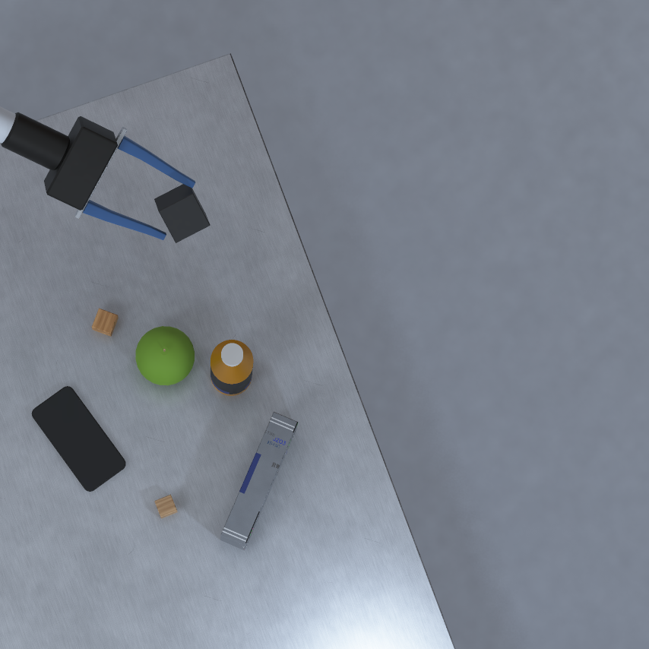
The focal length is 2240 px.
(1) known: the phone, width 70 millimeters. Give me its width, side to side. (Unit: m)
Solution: 0.07
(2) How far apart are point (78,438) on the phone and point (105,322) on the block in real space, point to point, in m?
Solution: 0.17
